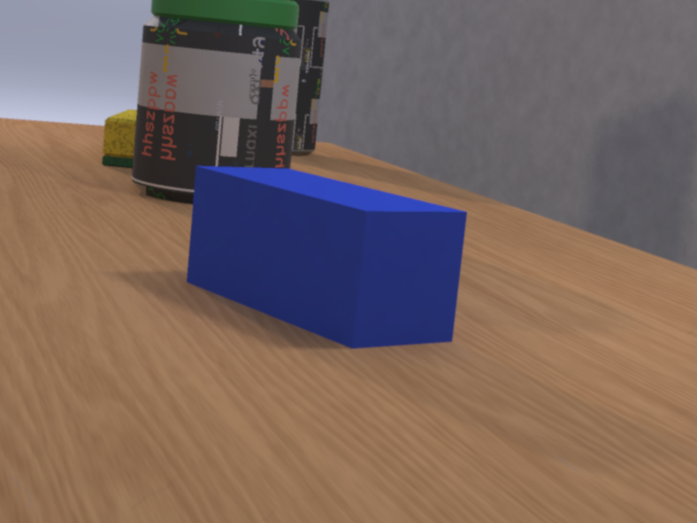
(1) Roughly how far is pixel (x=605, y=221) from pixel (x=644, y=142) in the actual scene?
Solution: around 272 millimetres
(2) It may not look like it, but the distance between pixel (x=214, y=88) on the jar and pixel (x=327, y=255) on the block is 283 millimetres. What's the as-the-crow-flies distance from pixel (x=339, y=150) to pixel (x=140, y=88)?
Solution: around 424 millimetres
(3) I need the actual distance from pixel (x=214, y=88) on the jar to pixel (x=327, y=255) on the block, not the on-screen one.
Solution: 283 millimetres
